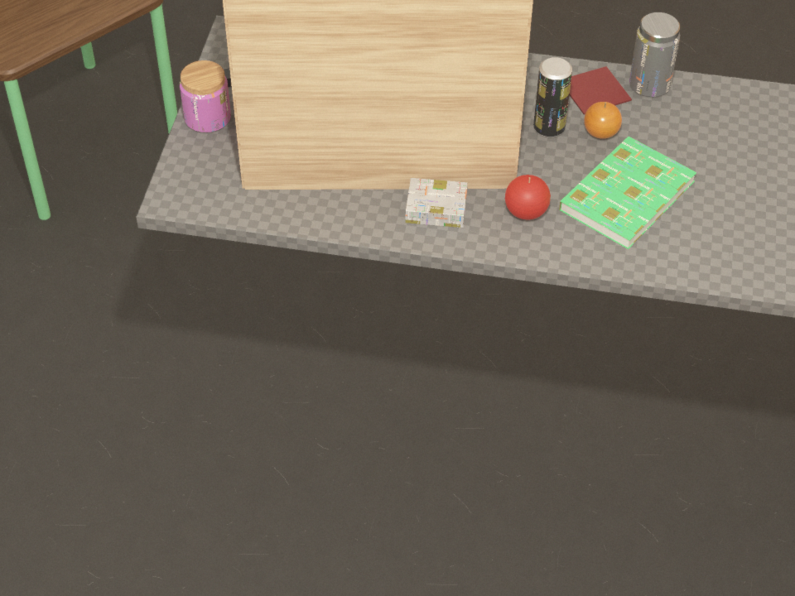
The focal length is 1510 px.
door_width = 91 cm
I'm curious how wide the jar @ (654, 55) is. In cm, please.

7

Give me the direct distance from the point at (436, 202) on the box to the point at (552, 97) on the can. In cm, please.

26

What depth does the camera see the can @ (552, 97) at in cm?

243

